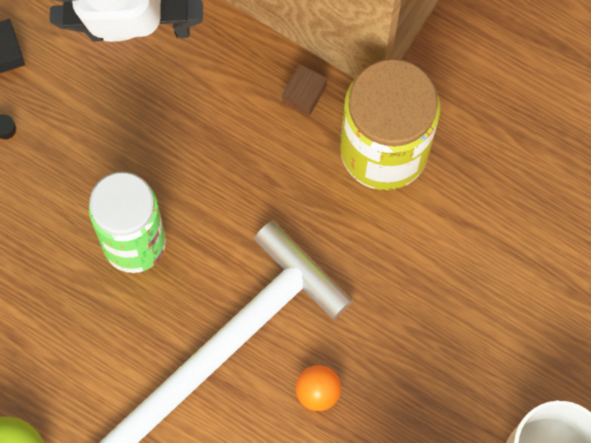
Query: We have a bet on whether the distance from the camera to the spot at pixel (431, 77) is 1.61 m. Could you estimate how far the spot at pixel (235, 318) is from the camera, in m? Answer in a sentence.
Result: The spot at pixel (235, 318) sits 1.79 m from the camera.
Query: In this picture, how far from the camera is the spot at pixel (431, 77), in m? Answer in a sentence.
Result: The depth of the spot at pixel (431, 77) is 1.87 m.
